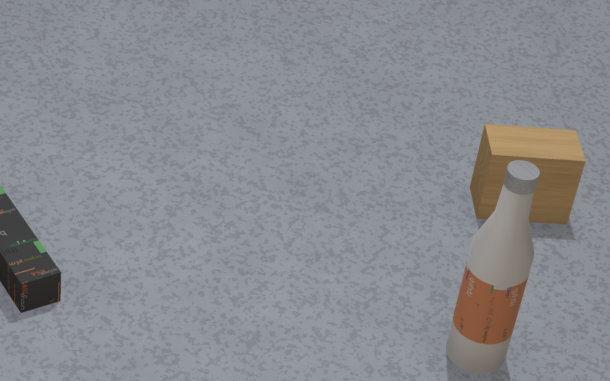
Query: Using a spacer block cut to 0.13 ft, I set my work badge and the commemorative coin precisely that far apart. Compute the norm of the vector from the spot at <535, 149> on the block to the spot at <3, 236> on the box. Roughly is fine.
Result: About 2 ft apart.
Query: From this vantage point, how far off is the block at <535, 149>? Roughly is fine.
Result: Looks like 5 ft.
